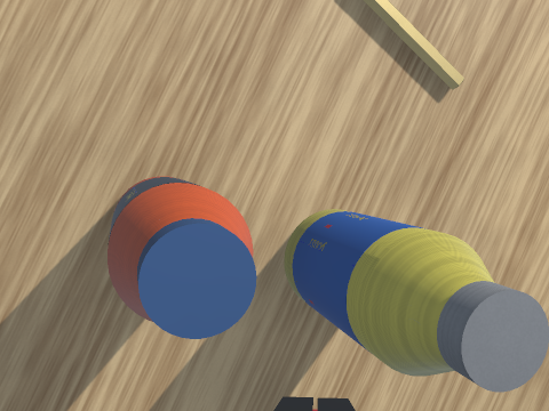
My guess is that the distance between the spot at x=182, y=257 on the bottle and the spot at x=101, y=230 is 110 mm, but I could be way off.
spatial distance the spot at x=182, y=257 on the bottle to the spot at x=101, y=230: 134 mm
